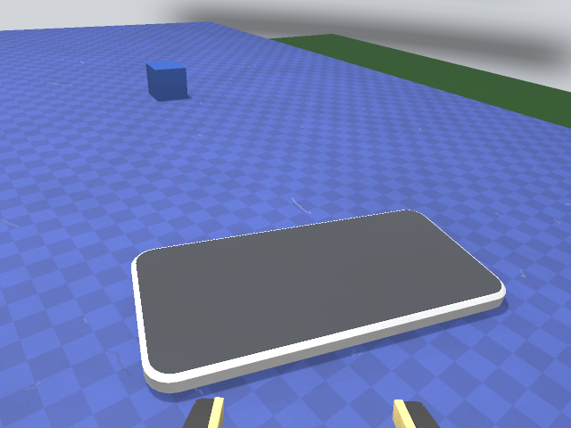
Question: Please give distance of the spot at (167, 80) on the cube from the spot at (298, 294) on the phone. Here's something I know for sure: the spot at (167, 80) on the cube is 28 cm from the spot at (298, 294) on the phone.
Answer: 28 cm

